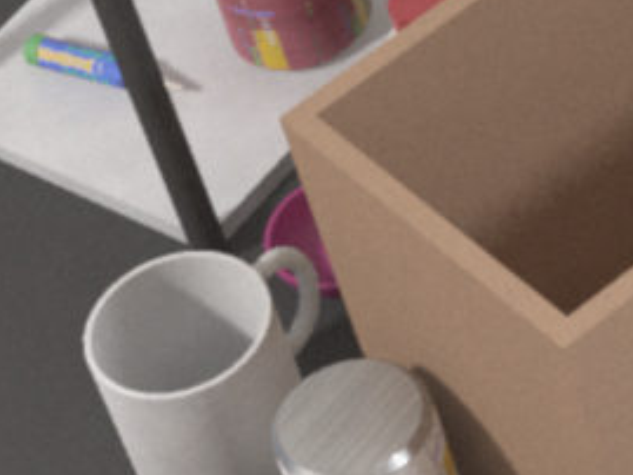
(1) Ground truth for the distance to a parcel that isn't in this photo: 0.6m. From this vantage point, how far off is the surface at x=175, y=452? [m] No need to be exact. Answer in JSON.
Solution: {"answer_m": 1.6}
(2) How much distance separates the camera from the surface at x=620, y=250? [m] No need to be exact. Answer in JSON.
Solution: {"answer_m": 1.7}
